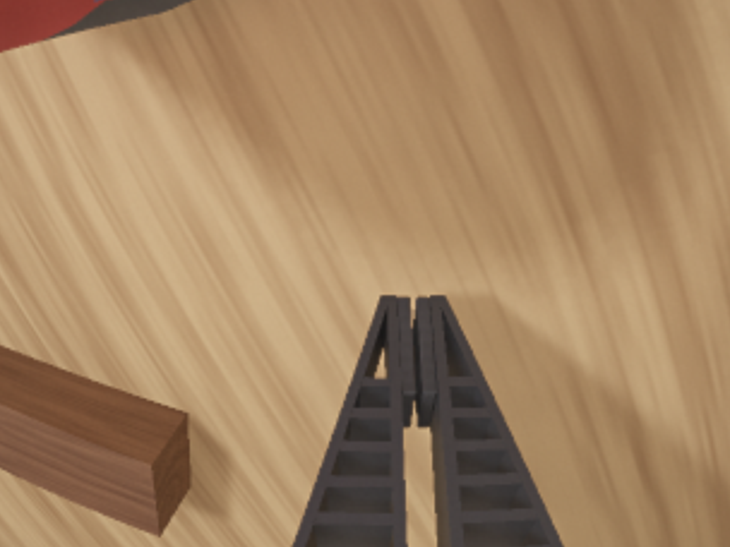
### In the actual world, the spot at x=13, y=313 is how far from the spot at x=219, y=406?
Approximately 2.5 inches.

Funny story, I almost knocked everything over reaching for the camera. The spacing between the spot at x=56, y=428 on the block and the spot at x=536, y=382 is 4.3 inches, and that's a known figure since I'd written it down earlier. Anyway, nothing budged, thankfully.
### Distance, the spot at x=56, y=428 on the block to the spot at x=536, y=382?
It comes to 4.3 inches.

